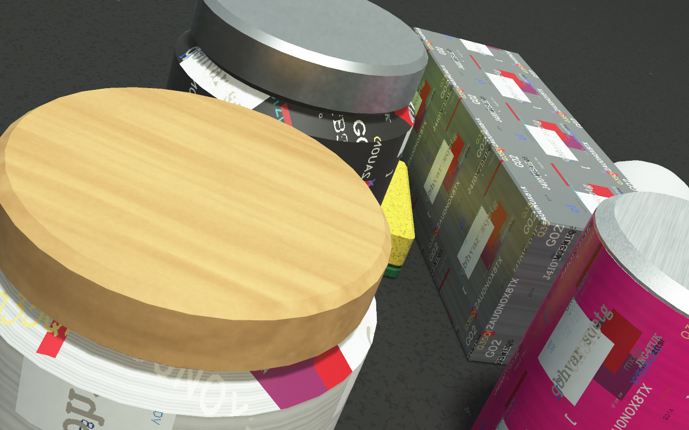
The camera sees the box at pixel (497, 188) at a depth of 34.1 cm.
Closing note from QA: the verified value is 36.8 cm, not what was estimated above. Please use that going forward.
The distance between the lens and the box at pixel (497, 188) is 36.8 cm.
